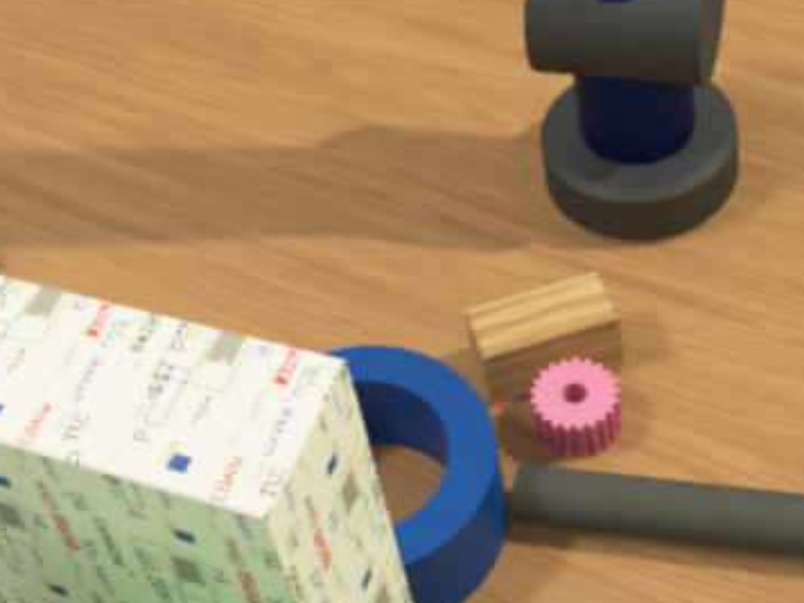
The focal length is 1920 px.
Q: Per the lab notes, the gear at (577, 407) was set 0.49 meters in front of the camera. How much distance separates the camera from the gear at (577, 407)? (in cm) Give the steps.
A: Distance from the camera ≈ 49.0 cm (as stated)
Answer: 49.0 cm
